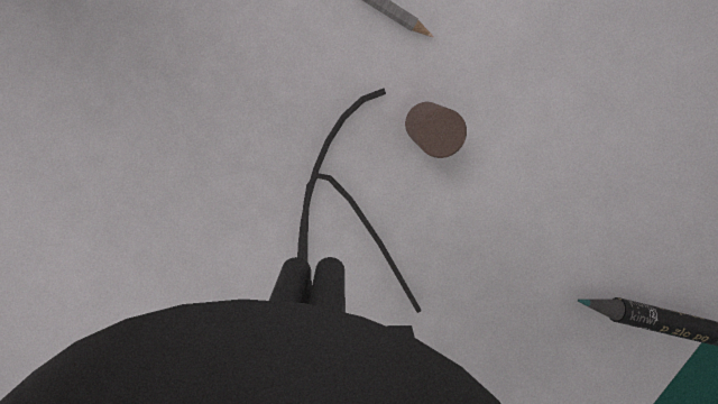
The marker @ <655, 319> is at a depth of 28 centimetres.
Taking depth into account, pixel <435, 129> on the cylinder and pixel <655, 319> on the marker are 22 centimetres apart.
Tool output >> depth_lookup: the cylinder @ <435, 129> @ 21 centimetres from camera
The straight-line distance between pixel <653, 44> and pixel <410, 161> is 16 centimetres.
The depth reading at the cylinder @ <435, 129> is 21 centimetres.
